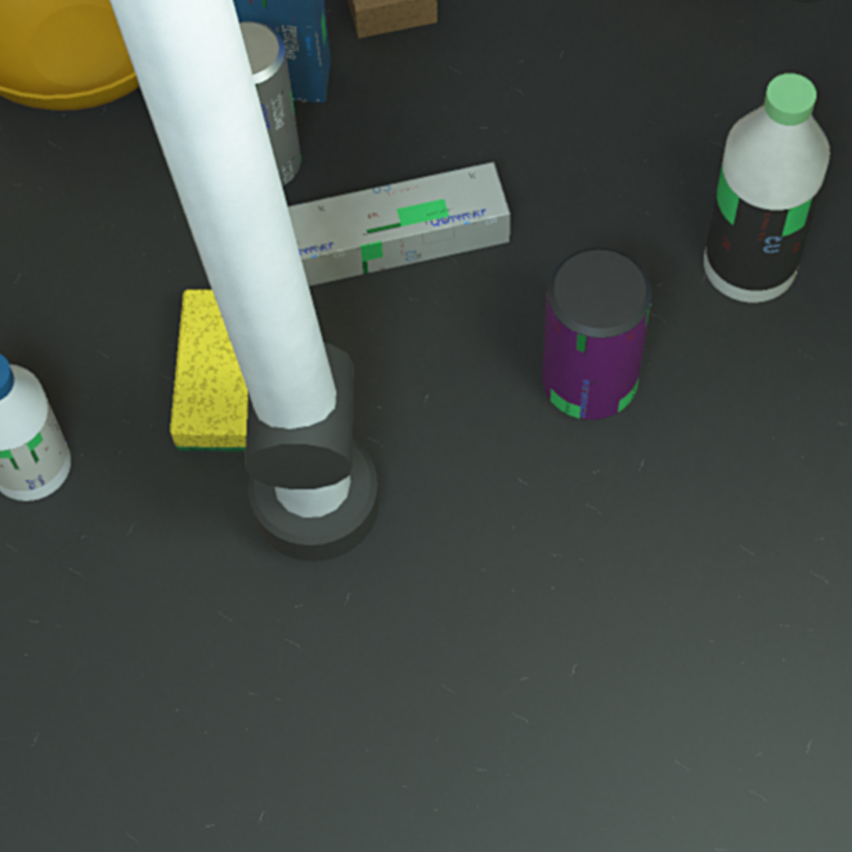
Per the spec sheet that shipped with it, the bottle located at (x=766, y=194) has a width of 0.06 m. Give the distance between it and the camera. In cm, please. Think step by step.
Real size ~ 6.0 cm (your figure)
Edge pixels: (720, 174), (816, 200)
Size in the image = sqrt((816 - 720)**2 + (200 - 174)**2) = 99 px
Focal length ~ 1900 px
Distance = focal length * real size / size in the image = 1900 * 6.0 / 99 = 115.2 cm
